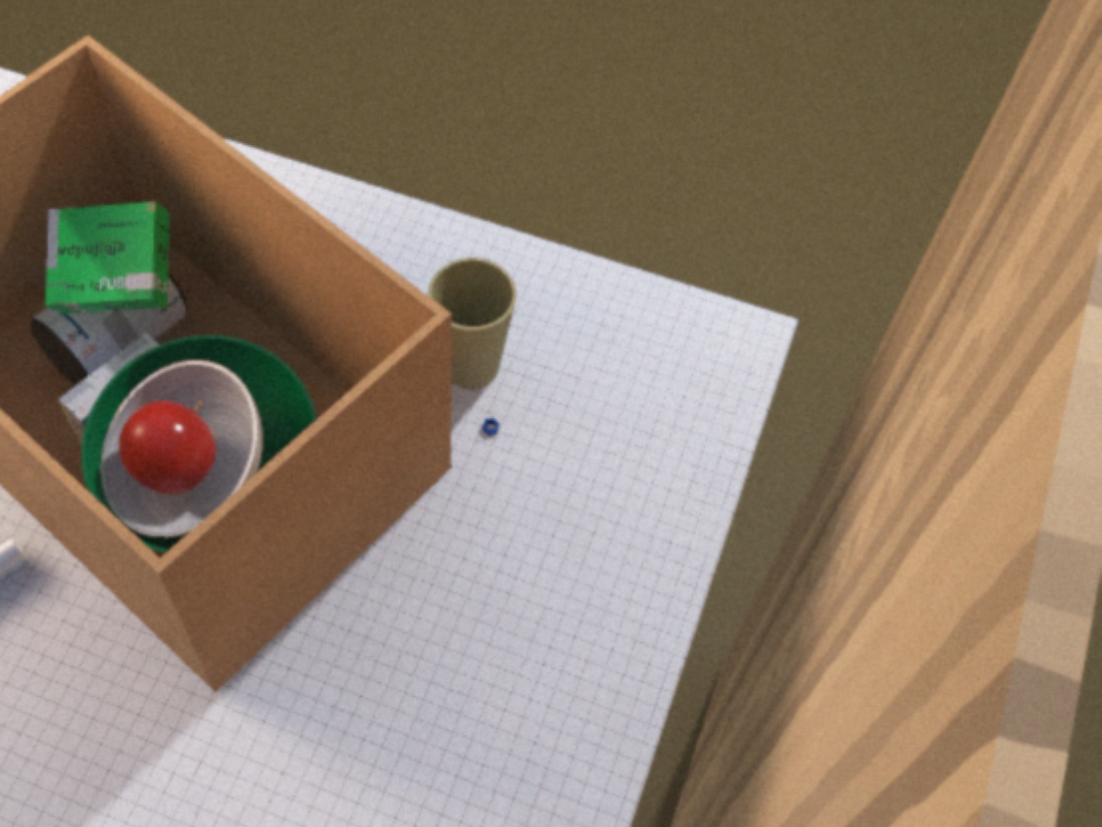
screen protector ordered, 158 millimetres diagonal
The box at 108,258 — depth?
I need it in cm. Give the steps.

Actual size ≈ 9.6 cm
Edge pixels: (46, 261), (167, 254)
Size in pixels = √((167 - 46)² + (261 - 254)²) = 121 px
Focal length ≈ 1350 px
Distance = focal length × actual size / size in pixels = 1350 × 9.6 / 121 = 107.1 cm
